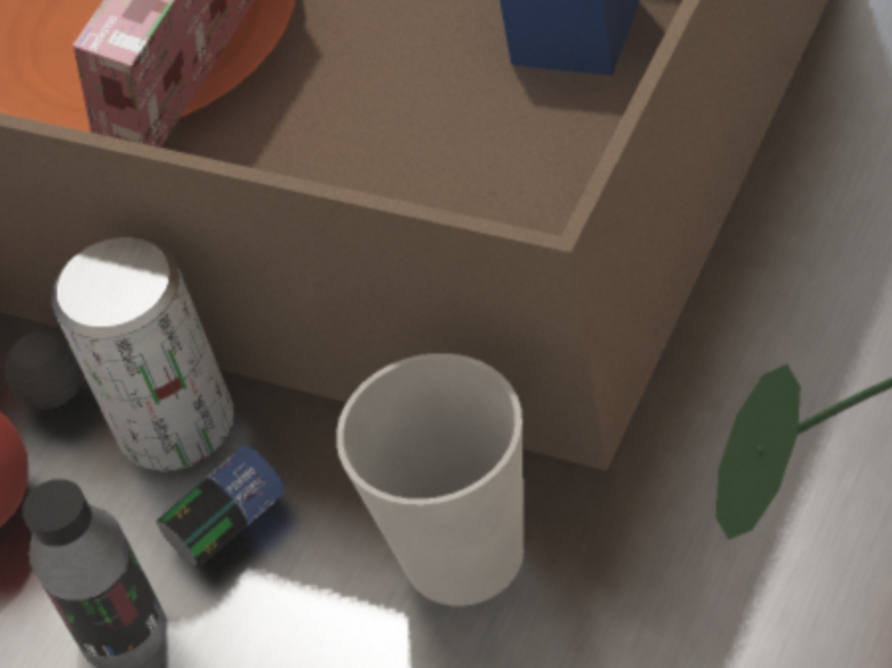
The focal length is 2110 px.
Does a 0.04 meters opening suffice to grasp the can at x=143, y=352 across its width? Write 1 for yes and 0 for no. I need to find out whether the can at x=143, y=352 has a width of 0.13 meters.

0

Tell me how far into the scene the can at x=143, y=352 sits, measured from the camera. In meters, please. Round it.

I'd say 1.05 meters.

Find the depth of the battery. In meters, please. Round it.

That's 1.08 meters.

